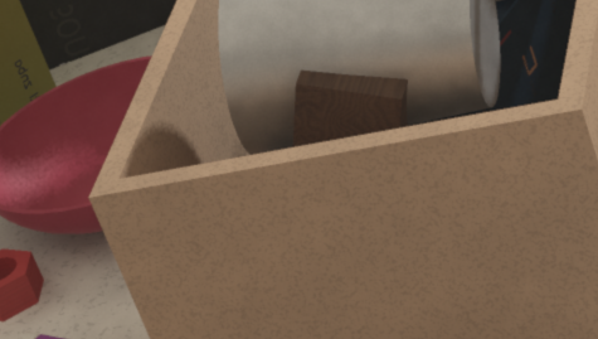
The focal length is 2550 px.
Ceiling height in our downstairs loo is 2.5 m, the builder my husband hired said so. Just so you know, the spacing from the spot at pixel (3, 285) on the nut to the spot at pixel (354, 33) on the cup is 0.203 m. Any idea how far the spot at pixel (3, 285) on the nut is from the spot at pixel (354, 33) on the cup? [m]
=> 0.203 m
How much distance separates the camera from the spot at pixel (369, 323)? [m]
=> 0.838 m
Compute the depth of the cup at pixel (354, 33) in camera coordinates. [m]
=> 0.85 m
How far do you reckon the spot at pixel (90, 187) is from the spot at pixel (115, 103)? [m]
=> 0.046 m
